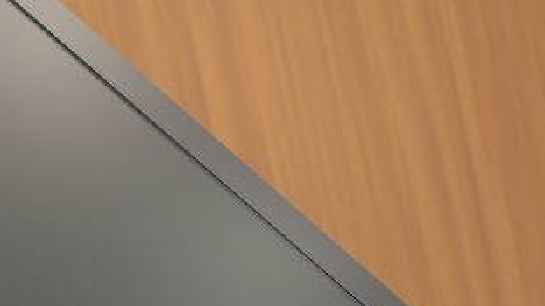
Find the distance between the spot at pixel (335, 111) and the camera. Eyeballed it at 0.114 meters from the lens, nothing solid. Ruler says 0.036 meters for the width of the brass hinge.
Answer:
0.147 meters
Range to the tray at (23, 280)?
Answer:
0.125 meters
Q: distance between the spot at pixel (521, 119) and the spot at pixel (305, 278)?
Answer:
0.078 meters
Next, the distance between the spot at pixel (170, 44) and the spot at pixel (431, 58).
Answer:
0.075 meters
